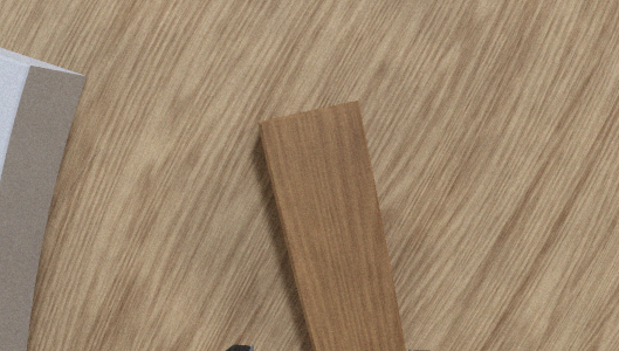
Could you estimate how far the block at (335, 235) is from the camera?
About 0.178 metres
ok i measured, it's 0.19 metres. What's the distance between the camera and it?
0.19 metres
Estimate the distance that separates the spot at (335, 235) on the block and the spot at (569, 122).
About 0.135 metres
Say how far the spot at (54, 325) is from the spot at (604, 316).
About 0.305 metres
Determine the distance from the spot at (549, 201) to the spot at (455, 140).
About 0.062 metres
